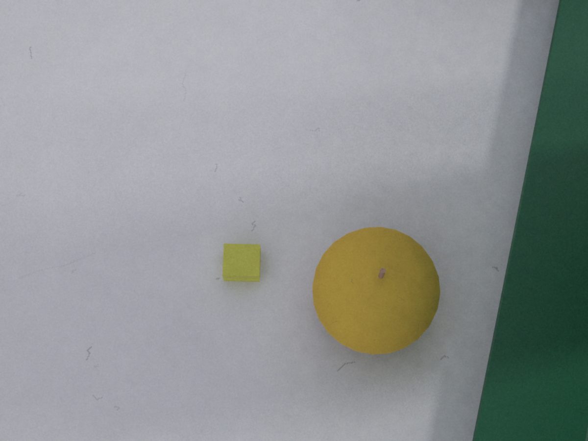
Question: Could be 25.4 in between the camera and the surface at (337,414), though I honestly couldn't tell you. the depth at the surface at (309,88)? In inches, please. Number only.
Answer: 23.6

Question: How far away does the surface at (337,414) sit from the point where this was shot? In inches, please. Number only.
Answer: 21.6

